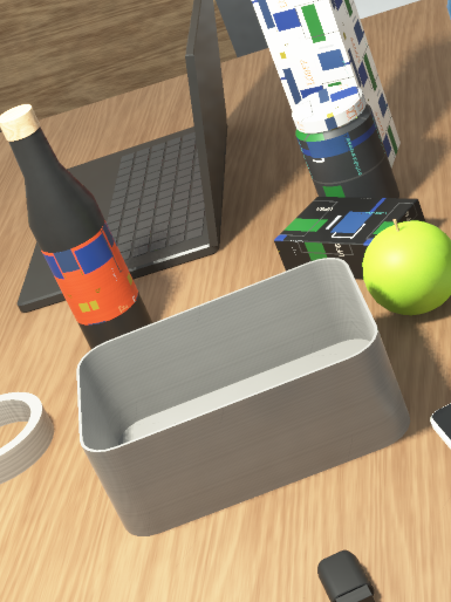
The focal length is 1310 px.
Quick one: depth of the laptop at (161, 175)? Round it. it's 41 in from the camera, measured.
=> According to the information above, 41 in.
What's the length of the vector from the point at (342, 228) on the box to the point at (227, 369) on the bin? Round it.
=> 5 in
